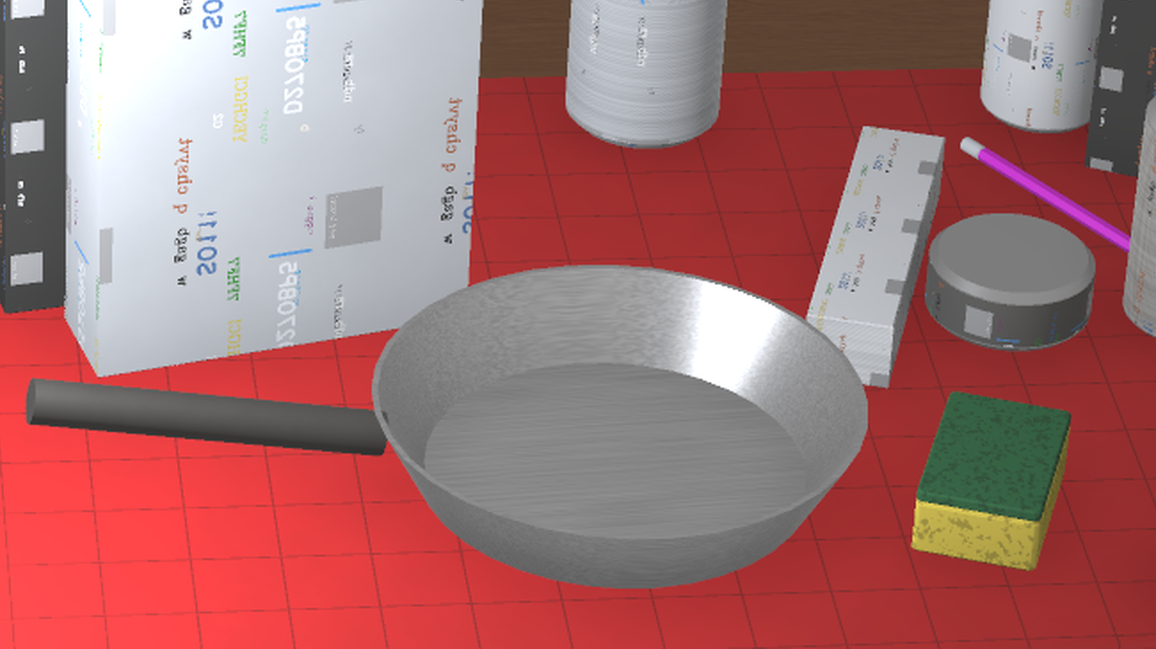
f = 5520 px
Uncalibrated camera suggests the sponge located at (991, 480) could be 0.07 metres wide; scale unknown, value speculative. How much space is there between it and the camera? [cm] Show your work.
Real size ≈ 6.3 cm
Opposite edges: (925, 468), (1056, 492)
Size in pixels = √((1056 − 925)² + (492 − 468)²) = 133 px
Depth = focal length × real size / size in pixels = 5520 × 6.3 / 133 = 261.5 cm
